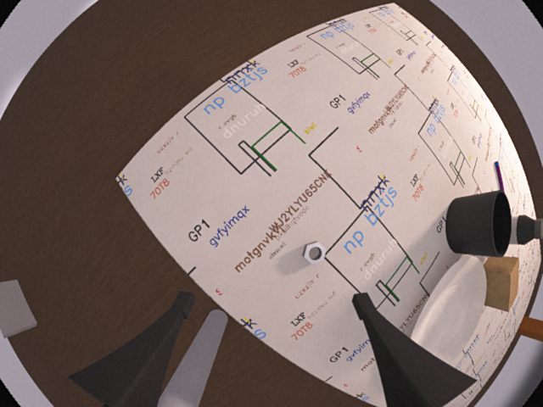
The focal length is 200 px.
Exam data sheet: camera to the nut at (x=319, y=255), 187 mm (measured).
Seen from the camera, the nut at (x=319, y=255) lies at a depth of 187 mm.
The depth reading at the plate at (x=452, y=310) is 188 mm.
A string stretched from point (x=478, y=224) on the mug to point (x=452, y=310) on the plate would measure 152 mm.
